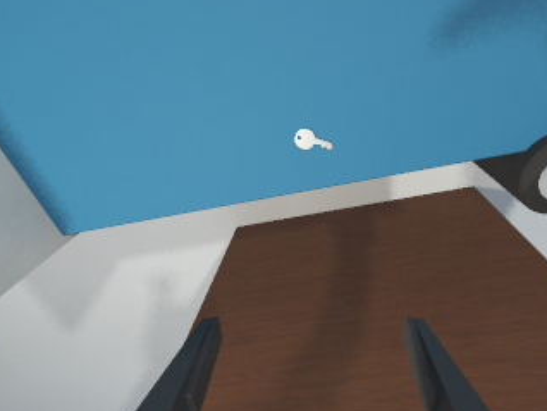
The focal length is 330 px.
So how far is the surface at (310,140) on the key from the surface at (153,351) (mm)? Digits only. 1487
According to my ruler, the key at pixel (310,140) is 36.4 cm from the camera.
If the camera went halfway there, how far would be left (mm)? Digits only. 182
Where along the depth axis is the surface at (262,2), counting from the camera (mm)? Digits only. 324
